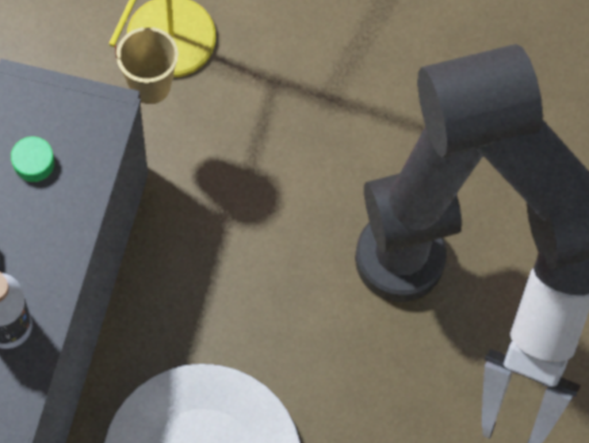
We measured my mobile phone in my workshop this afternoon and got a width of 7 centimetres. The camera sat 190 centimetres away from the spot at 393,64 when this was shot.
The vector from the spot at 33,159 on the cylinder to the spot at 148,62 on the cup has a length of 17 centimetres.
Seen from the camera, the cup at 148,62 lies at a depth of 173 centimetres.
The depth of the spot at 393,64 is 190 centimetres.
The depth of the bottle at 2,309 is 151 centimetres.
